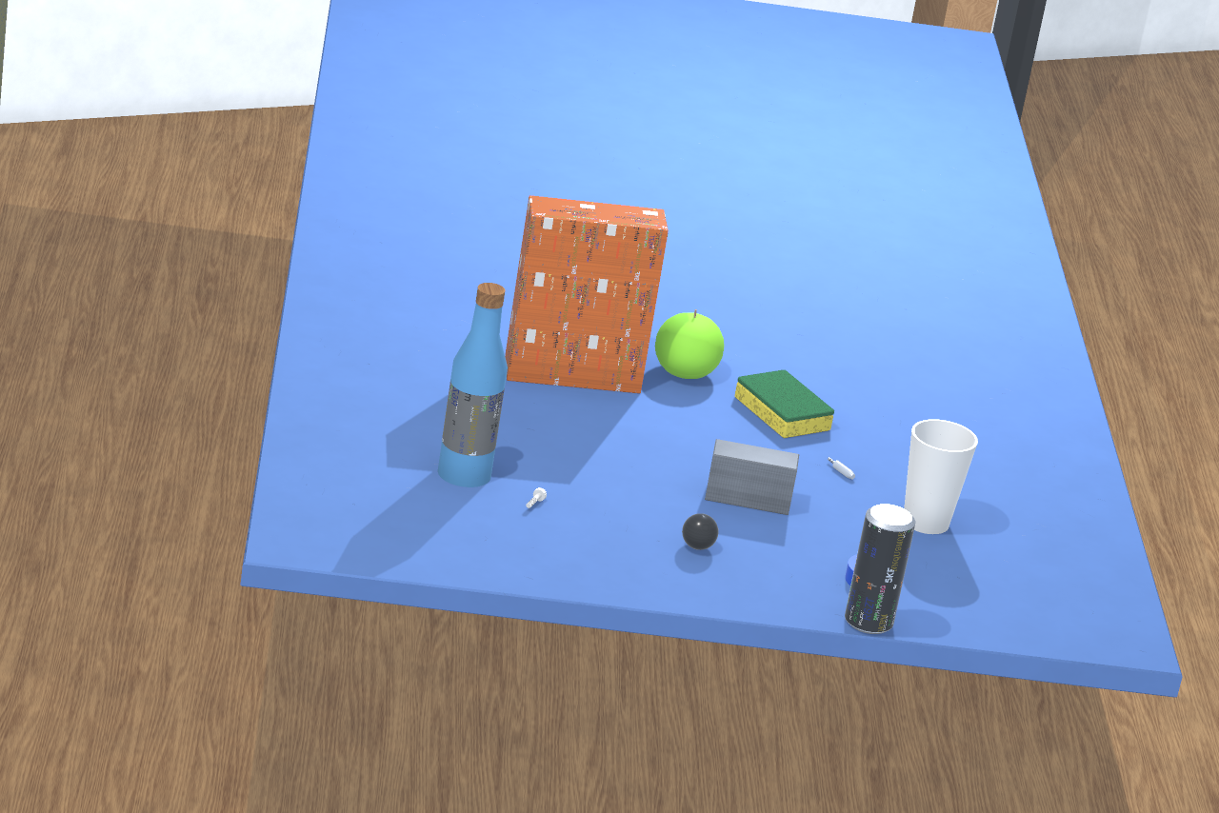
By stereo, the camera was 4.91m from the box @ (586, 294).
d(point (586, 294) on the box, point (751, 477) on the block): 0.38m
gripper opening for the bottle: 0.07m
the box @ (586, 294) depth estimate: 4.91m
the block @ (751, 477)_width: 0.11m
